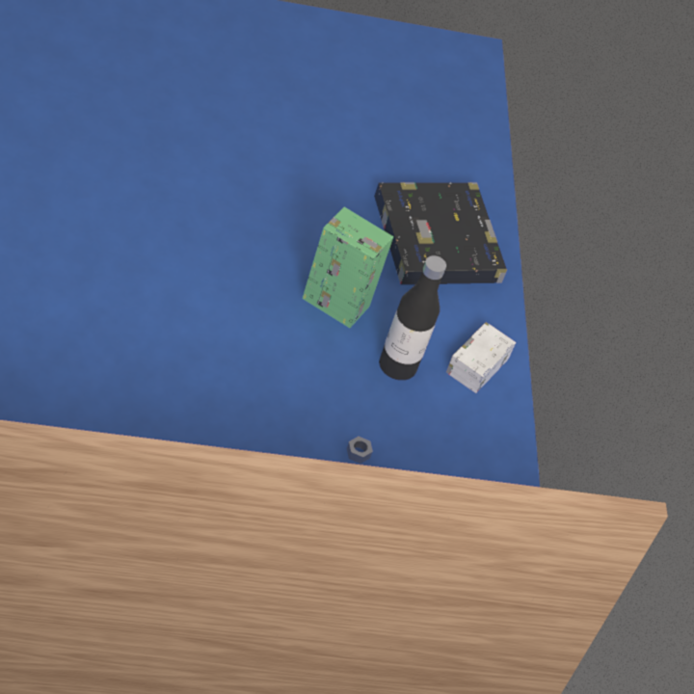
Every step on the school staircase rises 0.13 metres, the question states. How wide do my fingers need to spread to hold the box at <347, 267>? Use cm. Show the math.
Distance: about 280.5 cm
Edges: (315, 256), (378, 278)
Span in pixels = sqrt((378 - 315)^2 + (278 - 256)^2) = 67 px
Focal length: about 1880 px
True span = distance * span in pixels / focal length = 280.5 * 67 / 1880 = 10.0 cm
